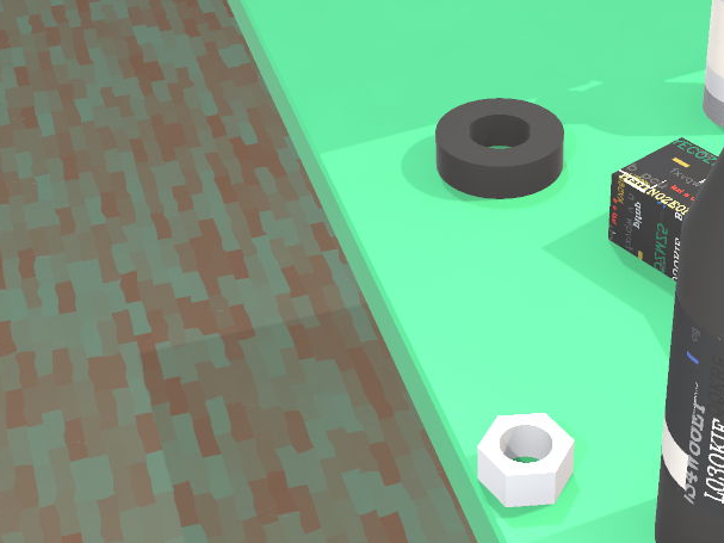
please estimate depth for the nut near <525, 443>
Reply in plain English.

The distance between the lens and the nut near <525, 443> is 573 mm.

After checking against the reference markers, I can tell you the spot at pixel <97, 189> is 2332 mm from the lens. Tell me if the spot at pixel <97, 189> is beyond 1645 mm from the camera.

yes

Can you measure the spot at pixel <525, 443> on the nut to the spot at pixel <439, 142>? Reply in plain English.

The segment joining the spot at pixel <525, 443> on the nut and the spot at pixel <439, 142> has a length of 211 mm.

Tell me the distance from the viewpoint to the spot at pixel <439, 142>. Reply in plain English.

The camera is separated from the spot at pixel <439, 142> by 756 mm.

